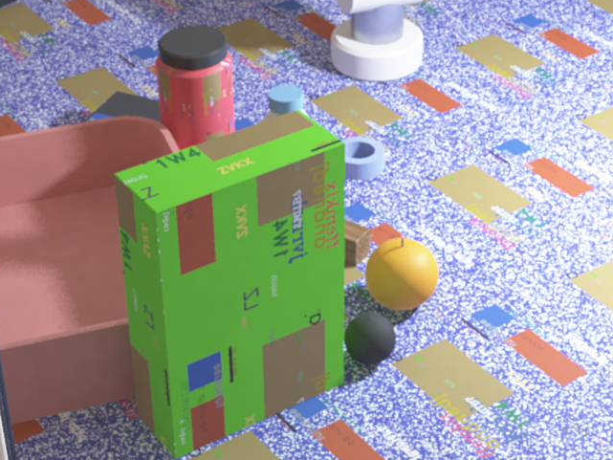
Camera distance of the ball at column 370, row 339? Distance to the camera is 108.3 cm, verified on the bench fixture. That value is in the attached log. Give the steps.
Depth ≈ 108.3 cm (your figure)
So the depth is 108.3 cm.
